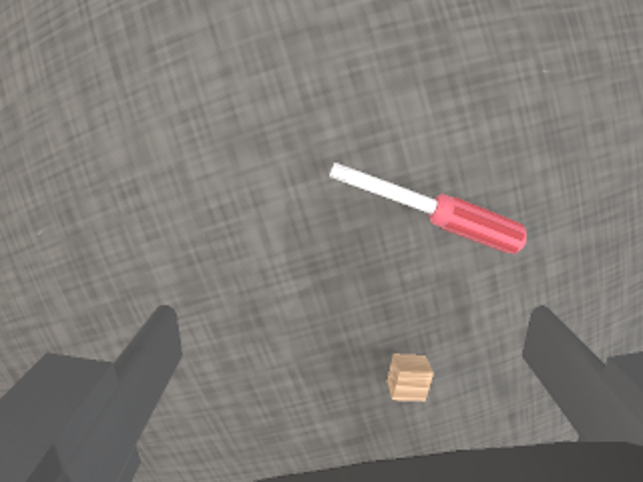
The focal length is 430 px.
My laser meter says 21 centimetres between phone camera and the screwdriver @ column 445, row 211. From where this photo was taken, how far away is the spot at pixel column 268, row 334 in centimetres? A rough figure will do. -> That's 25 centimetres.
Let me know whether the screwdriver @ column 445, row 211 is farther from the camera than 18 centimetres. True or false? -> True
